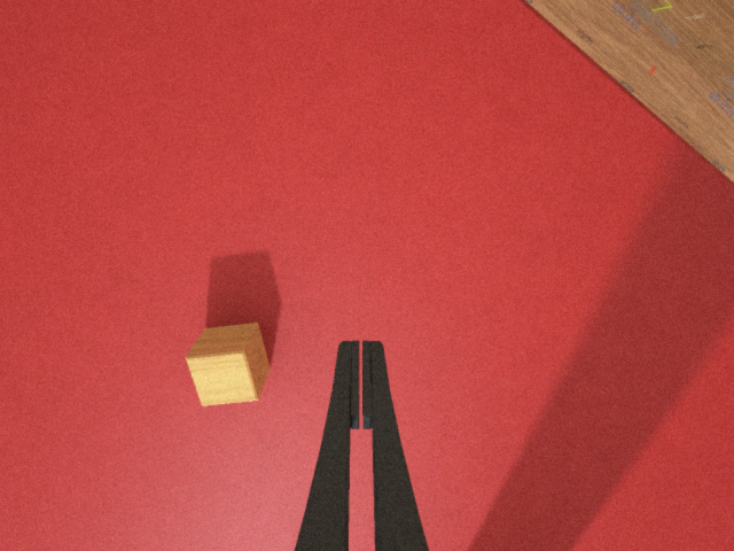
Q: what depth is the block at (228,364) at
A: 22.7 centimetres
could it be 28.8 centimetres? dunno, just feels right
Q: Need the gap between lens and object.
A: 22.7 centimetres
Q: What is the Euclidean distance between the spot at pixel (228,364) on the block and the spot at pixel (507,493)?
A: 18.6 centimetres
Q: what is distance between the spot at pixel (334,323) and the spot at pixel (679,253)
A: 17 centimetres
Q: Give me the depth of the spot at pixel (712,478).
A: 28.2 centimetres
